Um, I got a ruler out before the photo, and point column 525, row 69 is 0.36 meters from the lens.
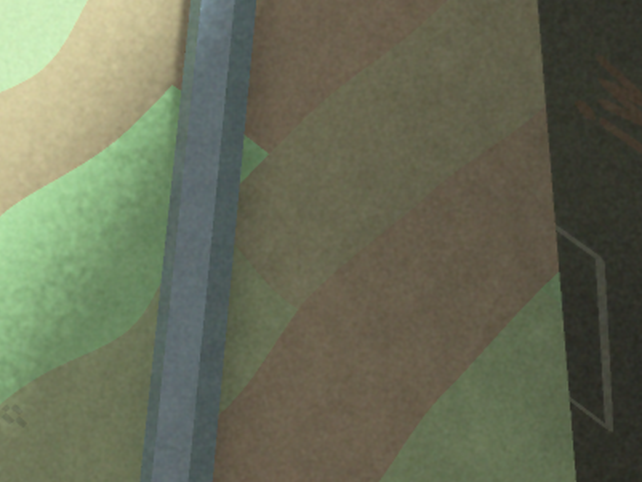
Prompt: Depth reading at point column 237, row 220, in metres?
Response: 0.354

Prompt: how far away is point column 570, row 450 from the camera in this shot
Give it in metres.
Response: 0.333

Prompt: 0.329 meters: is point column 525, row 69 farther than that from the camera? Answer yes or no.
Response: Yes

